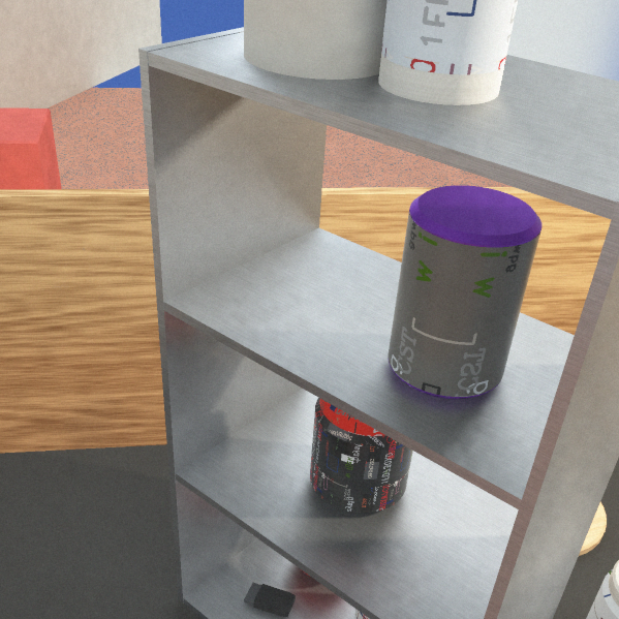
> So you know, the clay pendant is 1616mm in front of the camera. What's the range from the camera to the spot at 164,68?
About 455mm.
